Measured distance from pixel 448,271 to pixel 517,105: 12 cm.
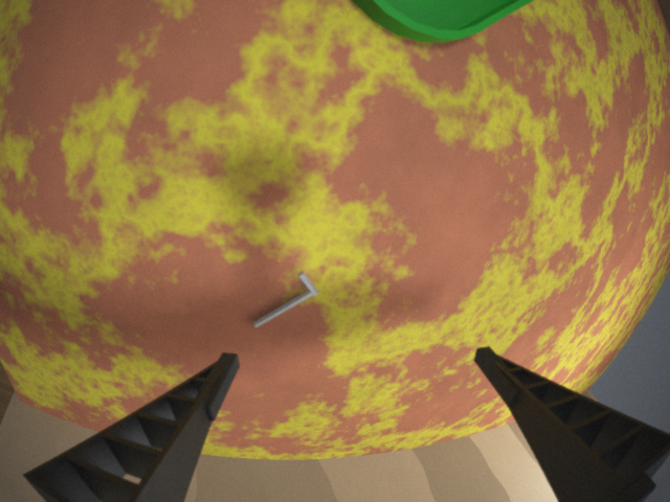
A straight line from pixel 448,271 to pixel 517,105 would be 12 cm long.
